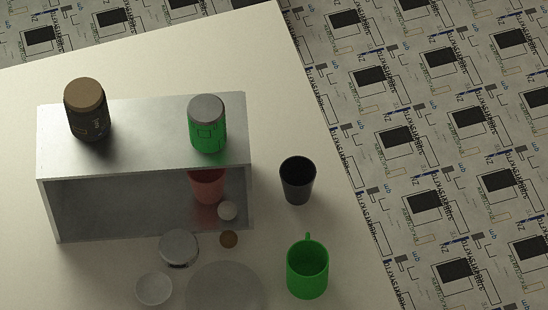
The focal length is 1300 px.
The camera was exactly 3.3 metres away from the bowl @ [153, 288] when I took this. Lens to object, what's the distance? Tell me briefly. It's 3.3 metres.
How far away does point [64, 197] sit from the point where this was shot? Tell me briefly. It's 3.43 metres away.
